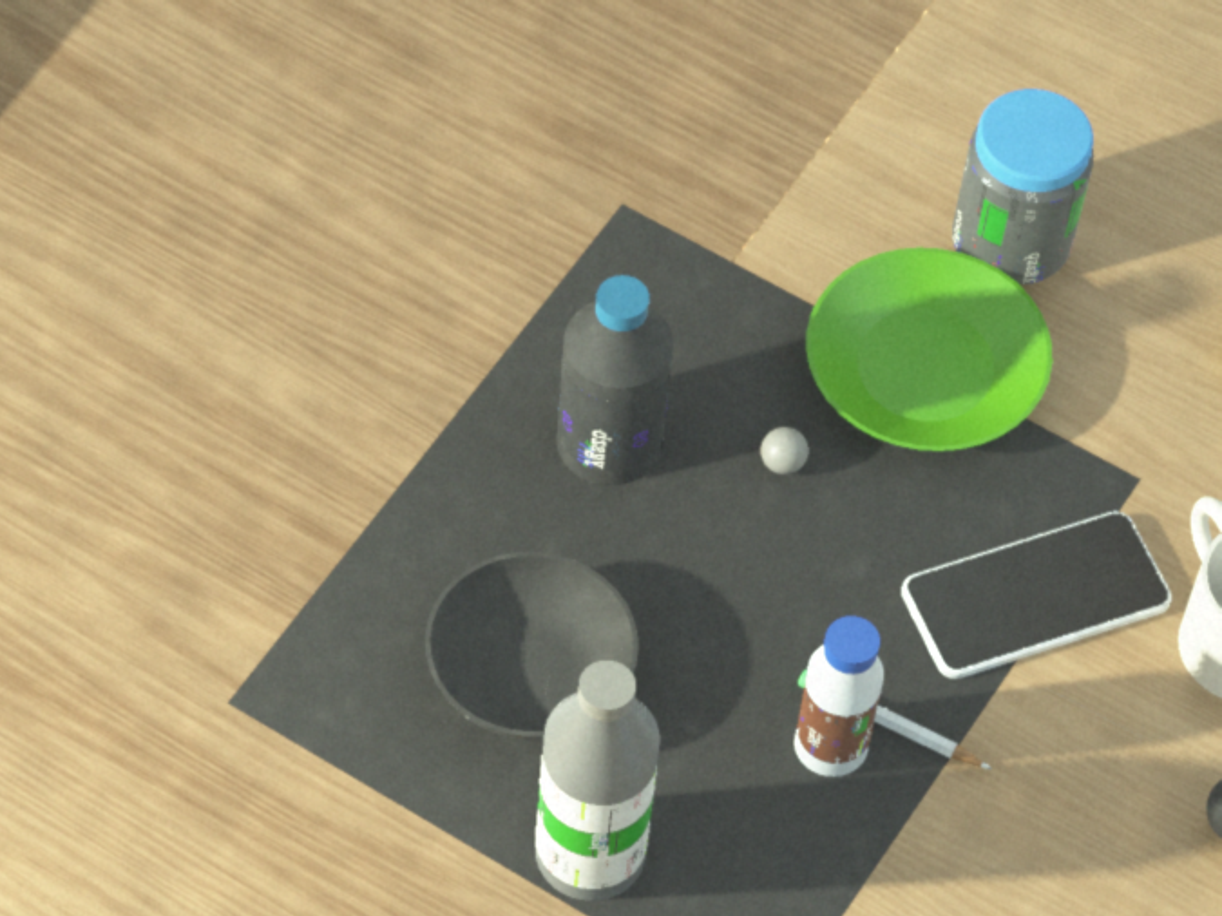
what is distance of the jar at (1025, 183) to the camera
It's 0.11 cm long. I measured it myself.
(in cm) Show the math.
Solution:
0.11 cm can't be right, so I'll go by the picture.
True size ≈ 11.3 cm
Opposite edges: (1002, 270), (1047, 90)
Size in the image = √((1047 - 1002)² + (270 - 90)²) = 186 px
Focal length ≈ 4070 px
Depth = focal length · true size / size in the image = 4070 · 11.3 / 186 = 247.3 cm
